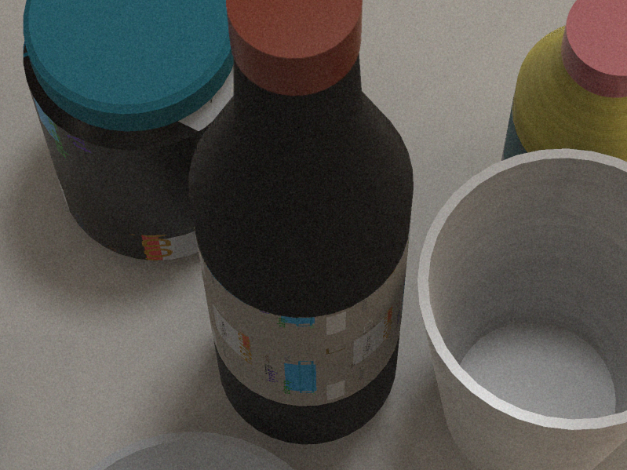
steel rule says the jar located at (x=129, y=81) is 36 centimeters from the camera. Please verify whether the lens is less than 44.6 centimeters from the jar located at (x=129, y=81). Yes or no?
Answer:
Yes.
